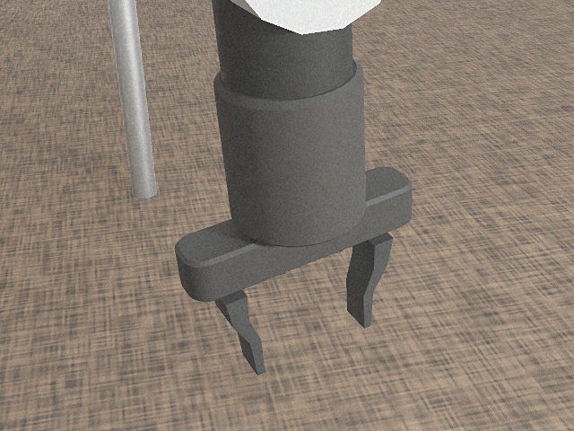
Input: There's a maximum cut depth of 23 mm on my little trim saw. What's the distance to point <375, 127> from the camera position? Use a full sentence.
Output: Along the camera's viewing axis, point <375, 127> is 1050 mm out.
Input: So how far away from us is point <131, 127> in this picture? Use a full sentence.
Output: Point <131, 127> is at a depth of 835 mm.
